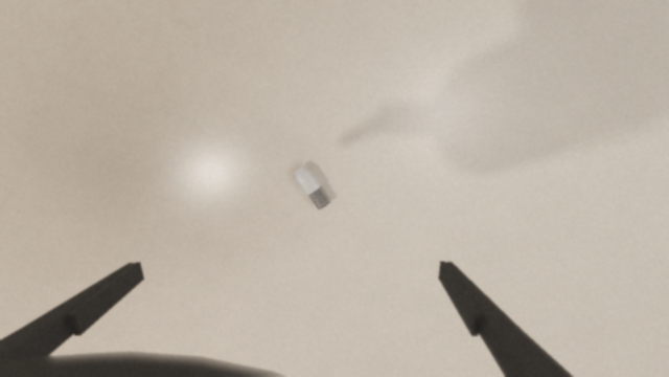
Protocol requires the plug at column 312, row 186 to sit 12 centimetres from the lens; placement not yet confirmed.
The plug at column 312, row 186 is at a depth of 21 centimetres.
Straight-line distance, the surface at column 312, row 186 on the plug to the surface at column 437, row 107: 11 centimetres.
